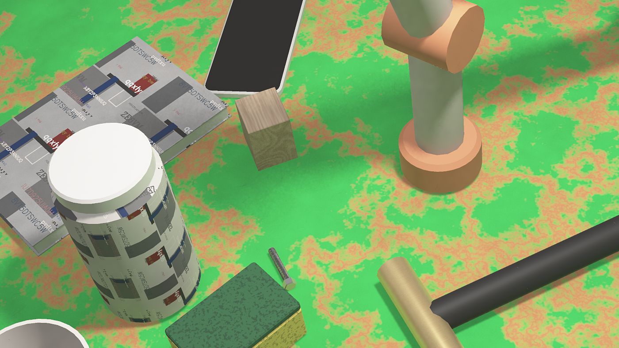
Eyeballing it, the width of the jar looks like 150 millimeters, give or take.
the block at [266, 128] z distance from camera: 865 millimeters
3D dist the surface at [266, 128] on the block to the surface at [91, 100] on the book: 197 millimeters
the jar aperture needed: 79 millimeters
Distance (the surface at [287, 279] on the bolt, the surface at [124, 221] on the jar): 154 millimeters
